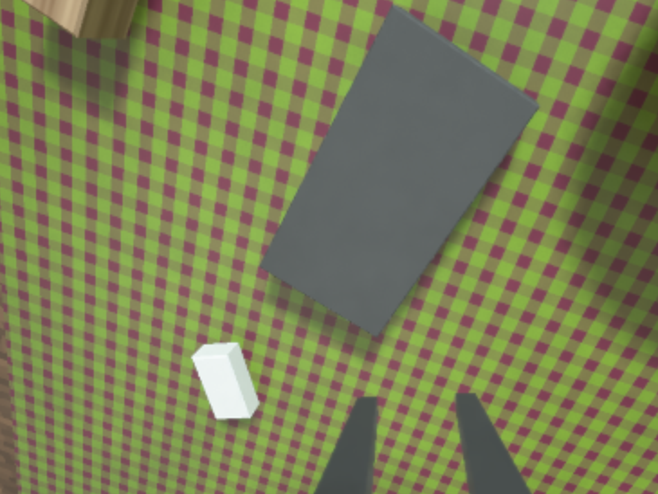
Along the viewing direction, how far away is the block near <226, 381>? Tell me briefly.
The distance between the lens and the block near <226, 381> is 30.8 cm.
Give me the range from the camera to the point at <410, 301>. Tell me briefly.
The depth of the point at <410, 301> is 27.3 cm.
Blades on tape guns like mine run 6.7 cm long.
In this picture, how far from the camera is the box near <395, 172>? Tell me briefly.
The box near <395, 172> has a depth from the camera of 22.3 cm.
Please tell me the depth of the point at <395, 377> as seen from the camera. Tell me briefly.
The camera sees the point at <395, 377> at a depth of 29.4 cm.
